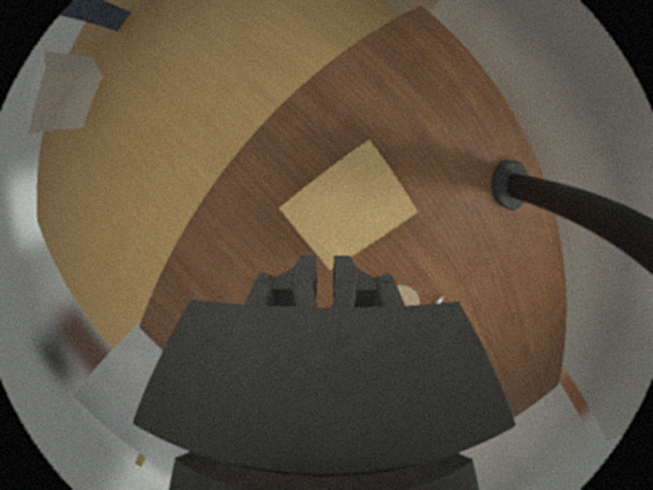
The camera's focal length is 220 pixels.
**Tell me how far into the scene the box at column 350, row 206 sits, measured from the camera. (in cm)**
26.9 cm

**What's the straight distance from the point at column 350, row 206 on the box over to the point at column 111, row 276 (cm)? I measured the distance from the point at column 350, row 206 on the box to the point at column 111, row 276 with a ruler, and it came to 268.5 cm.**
268.5 cm

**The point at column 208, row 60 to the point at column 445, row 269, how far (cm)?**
153.6 cm

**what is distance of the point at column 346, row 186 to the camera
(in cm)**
26.1 cm

